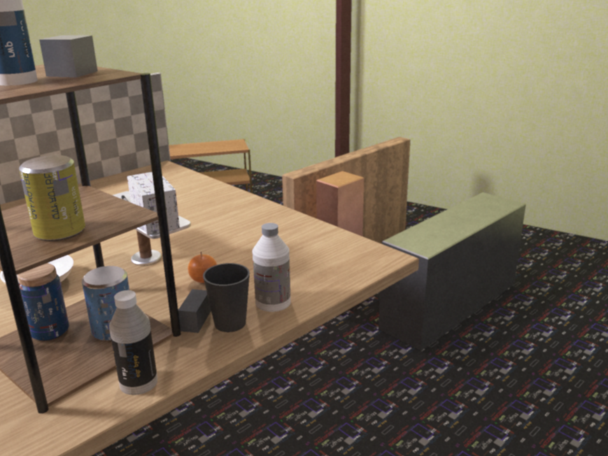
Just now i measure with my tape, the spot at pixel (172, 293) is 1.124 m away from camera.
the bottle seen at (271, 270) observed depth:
1.204 m
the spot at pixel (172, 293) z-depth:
1.124 m
